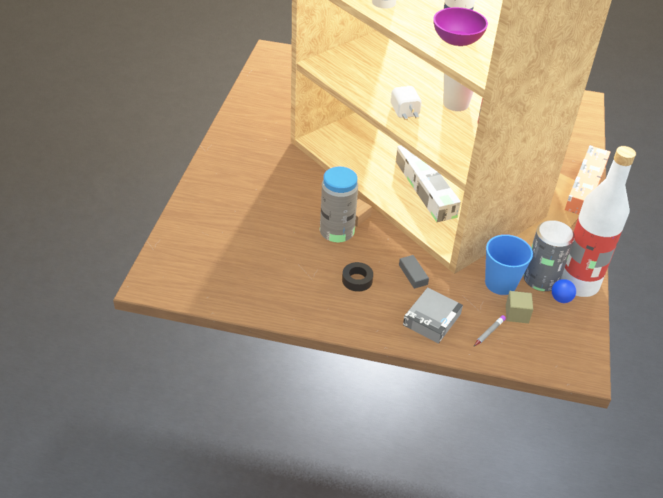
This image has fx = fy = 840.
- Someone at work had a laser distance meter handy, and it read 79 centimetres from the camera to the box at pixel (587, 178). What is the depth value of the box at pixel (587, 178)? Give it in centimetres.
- 79 centimetres
